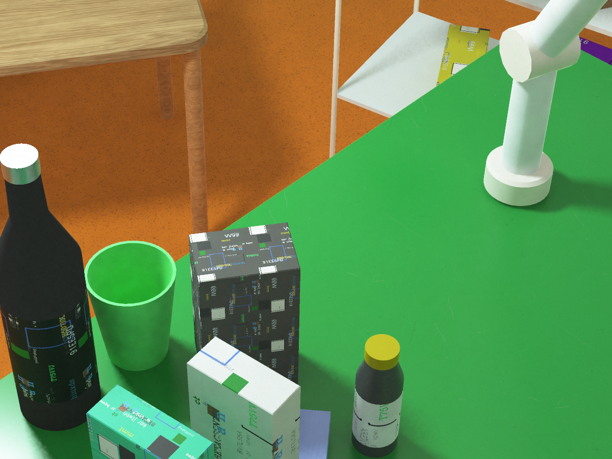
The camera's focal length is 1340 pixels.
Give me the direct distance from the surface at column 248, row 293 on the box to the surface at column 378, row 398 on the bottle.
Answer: 144 millimeters
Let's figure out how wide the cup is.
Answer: 73 millimeters
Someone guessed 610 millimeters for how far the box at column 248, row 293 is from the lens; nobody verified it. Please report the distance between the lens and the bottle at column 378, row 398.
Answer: 1161 millimeters
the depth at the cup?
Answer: 1295 millimeters
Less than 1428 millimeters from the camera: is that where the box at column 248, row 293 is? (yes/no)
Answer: yes
